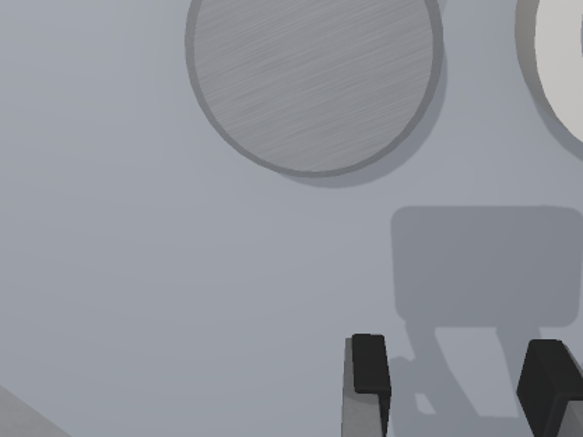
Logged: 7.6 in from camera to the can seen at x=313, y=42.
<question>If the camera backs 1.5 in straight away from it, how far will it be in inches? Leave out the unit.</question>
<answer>9.1</answer>
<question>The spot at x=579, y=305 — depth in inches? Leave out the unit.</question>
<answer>10.7</answer>
